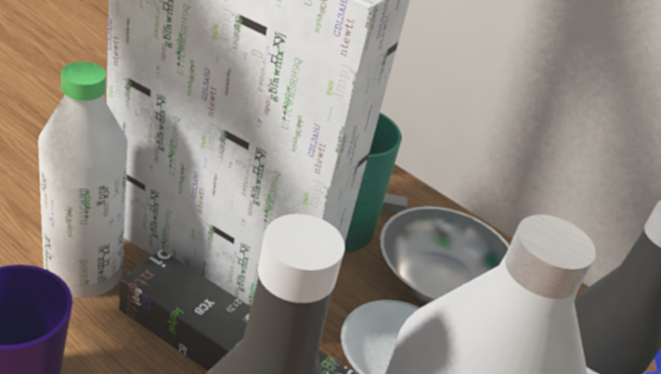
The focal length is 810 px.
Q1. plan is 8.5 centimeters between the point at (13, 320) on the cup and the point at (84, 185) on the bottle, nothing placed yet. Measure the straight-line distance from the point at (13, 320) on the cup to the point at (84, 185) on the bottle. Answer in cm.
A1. roughly 10.7 centimeters

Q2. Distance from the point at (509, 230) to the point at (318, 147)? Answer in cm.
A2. roughly 78.1 centimeters

